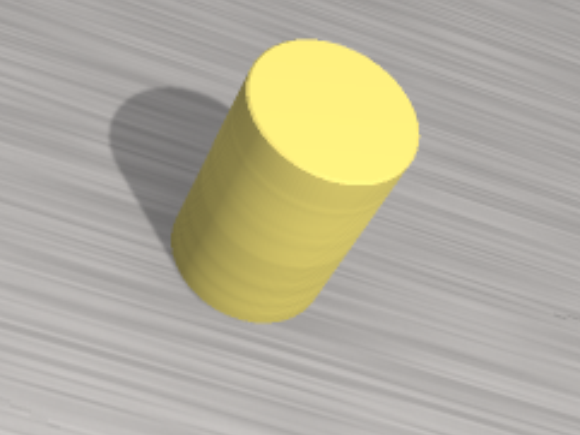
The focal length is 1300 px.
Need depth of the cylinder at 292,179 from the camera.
20.8 cm

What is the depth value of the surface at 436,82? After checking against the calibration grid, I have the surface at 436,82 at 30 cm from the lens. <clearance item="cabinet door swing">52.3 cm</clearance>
30 cm

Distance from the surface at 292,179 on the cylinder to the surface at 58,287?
5.1 cm

